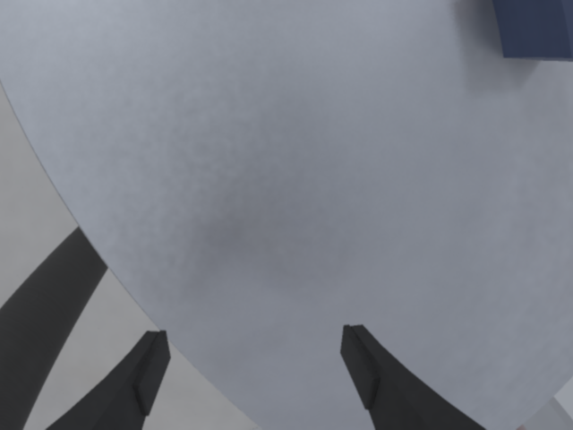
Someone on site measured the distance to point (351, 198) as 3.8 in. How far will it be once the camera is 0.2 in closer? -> 3.6 in
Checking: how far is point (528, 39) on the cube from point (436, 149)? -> 2.4 in
